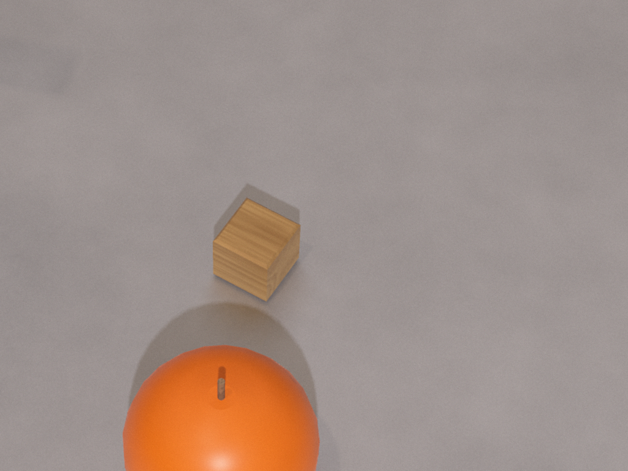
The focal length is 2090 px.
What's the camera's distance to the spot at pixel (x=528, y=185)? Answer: 0.828 m
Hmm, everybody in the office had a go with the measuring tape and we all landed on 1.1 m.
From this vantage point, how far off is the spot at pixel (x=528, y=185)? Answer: 1.1 m
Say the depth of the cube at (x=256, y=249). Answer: 1.032 m
